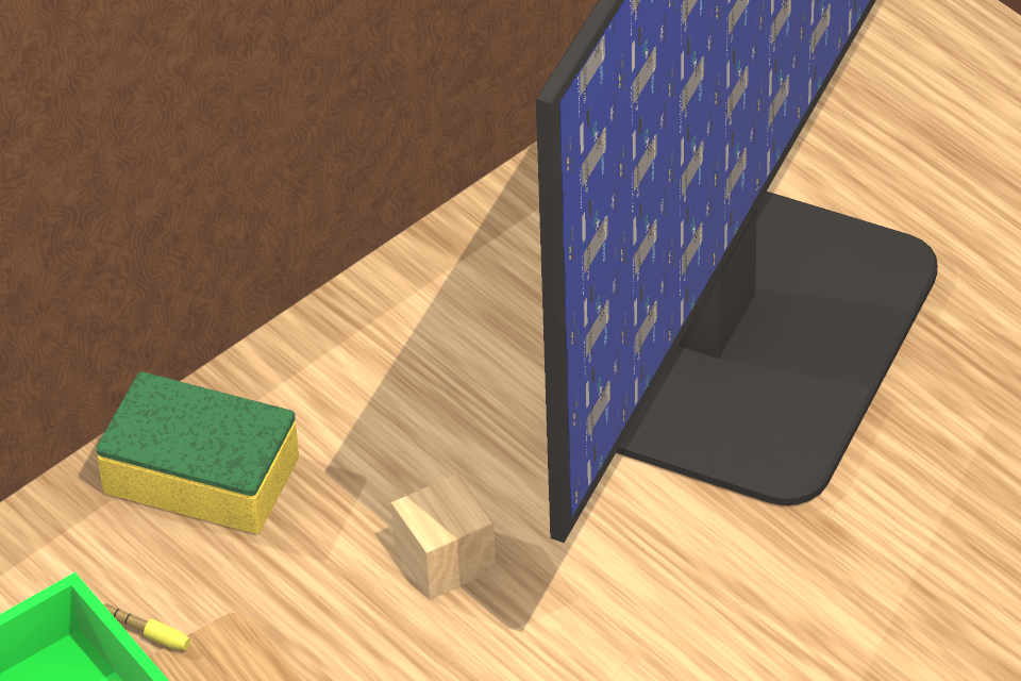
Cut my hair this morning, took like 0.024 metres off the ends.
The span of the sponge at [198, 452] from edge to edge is 0.07 metres.
